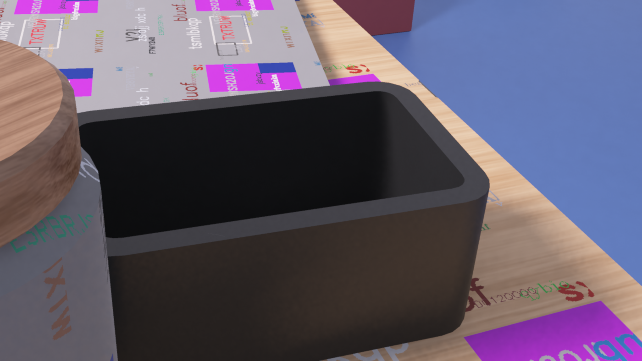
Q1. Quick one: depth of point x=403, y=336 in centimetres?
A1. 28.7 cm

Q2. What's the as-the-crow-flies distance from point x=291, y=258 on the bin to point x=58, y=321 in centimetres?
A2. 10.9 cm

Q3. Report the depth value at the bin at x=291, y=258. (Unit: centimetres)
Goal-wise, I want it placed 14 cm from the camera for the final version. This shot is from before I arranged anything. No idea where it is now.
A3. 25.3 cm

